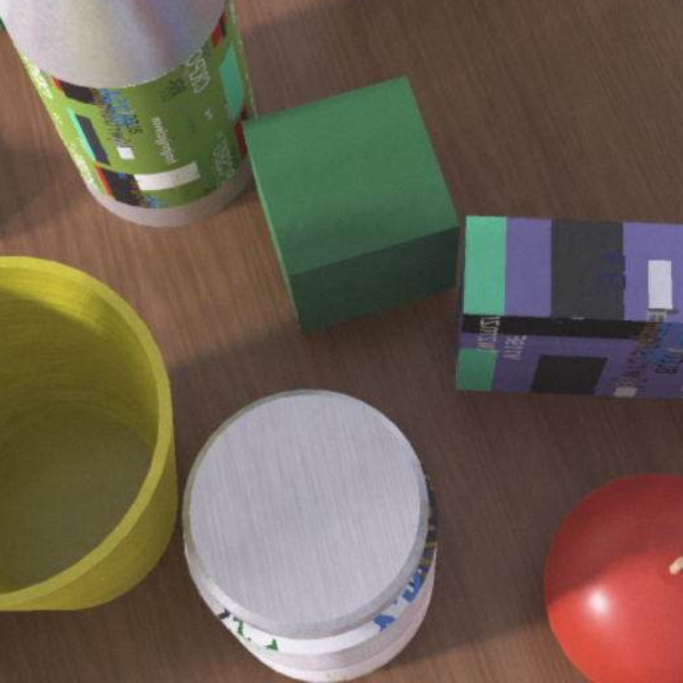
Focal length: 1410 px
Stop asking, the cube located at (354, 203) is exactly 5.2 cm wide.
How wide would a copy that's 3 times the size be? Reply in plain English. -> Going by the figure you gave, it's 15.6 cm.
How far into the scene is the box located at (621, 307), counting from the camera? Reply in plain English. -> That's 37.4 cm.
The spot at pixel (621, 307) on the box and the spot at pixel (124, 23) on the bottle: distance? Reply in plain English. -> Straight line: 14.8 cm.
